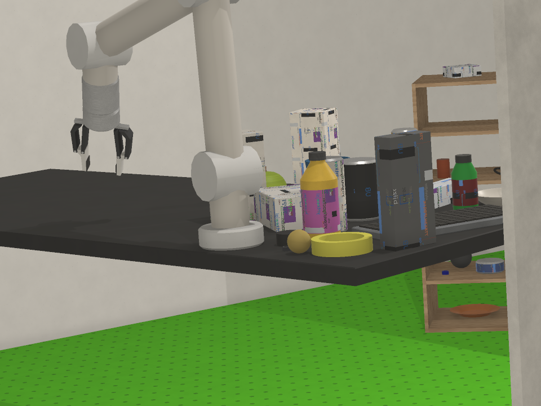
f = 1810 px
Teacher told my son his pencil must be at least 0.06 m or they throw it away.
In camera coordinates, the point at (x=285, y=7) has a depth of 6.01 m.
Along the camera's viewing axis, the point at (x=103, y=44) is 3.28 m out.
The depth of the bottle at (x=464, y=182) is 3.3 m.
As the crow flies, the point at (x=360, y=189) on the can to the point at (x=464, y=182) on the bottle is 0.19 m.
